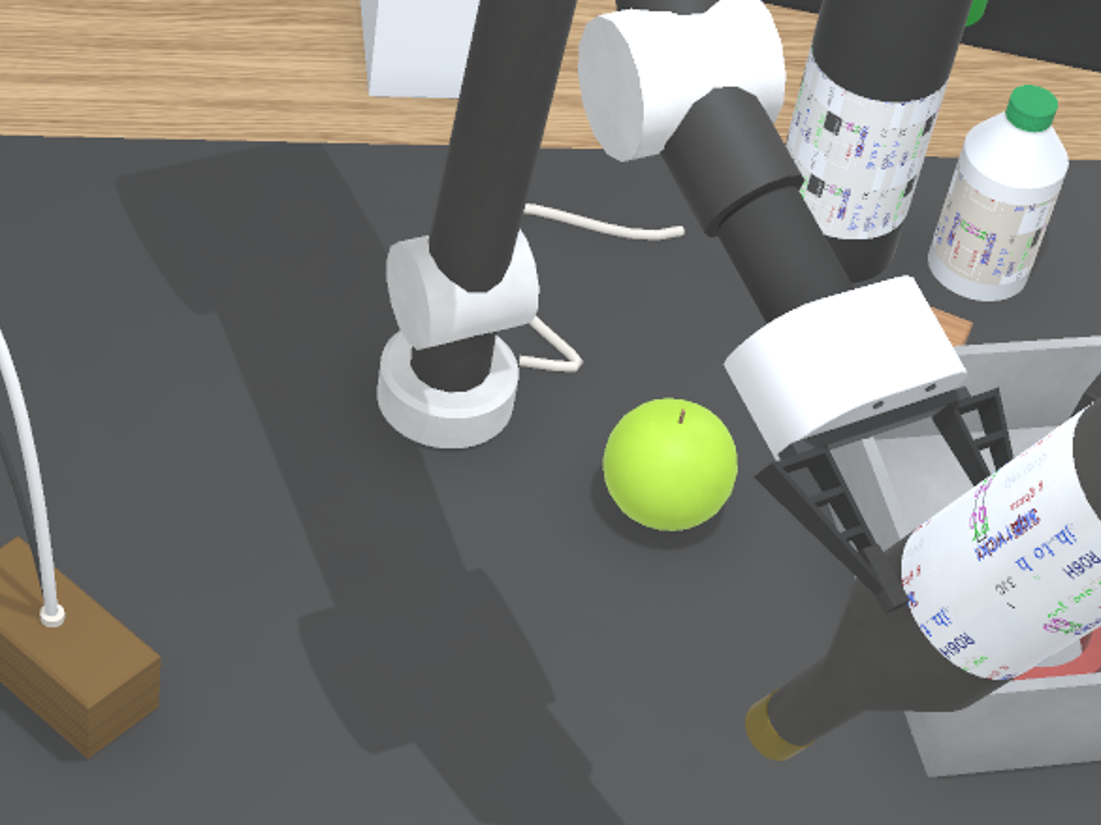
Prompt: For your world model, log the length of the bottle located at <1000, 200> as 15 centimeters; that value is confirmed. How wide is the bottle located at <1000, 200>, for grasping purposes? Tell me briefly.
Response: 7 centimeters wide.

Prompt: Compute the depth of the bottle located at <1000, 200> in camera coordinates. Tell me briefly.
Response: 179 centimeters from the camera.

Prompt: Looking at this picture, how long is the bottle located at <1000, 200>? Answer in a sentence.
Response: It's 15 centimeters long.

